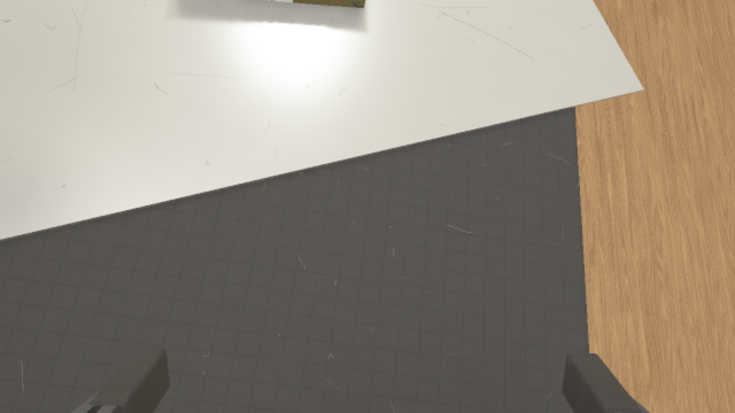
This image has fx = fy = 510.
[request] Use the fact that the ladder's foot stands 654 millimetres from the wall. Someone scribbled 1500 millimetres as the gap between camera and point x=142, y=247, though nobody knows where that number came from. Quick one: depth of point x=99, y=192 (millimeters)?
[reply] About 261 millimetres.
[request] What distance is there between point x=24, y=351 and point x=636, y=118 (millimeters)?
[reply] About 1644 millimetres.
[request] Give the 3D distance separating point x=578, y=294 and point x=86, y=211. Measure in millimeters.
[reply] About 262 millimetres.
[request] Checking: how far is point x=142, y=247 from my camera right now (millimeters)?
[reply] About 257 millimetres.
